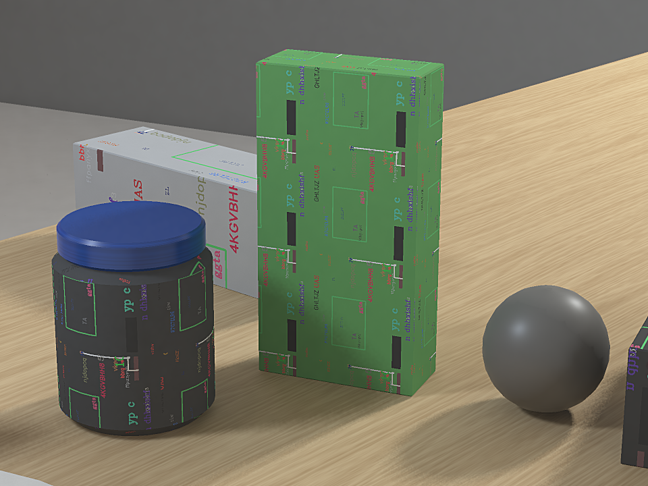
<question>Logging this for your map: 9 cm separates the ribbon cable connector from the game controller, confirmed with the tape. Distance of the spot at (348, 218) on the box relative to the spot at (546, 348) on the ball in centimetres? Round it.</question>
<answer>Close to 13 cm.</answer>
